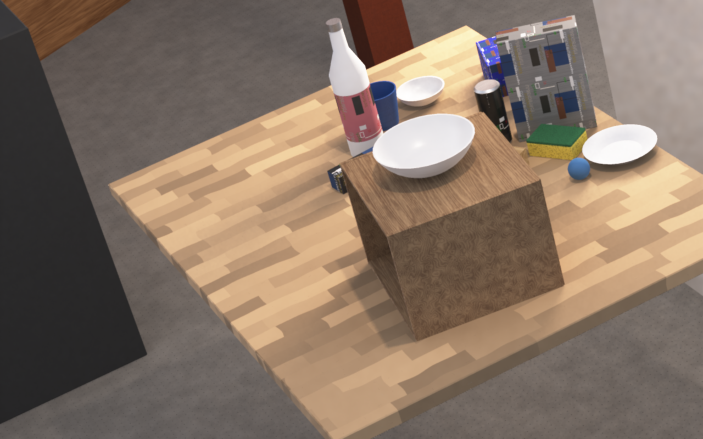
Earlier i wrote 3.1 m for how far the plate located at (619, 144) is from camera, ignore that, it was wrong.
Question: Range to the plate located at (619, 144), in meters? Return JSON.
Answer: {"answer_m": 3.9}

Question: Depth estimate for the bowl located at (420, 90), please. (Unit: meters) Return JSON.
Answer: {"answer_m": 4.29}

